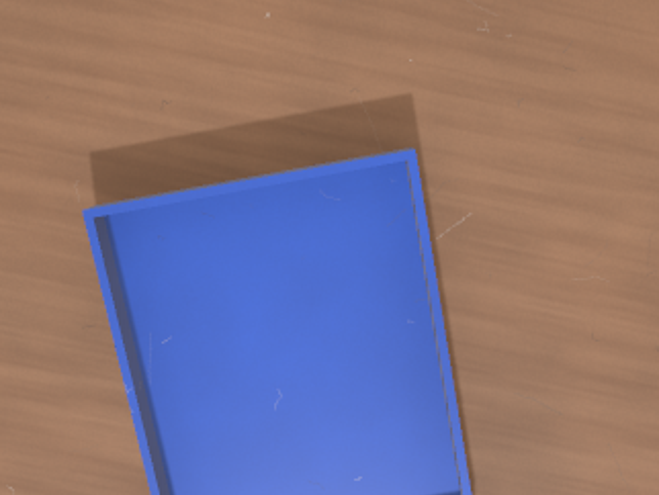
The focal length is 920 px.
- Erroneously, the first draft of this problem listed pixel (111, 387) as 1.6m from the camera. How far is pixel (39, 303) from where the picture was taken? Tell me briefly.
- 0.252m.
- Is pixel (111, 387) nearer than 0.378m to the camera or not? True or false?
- True
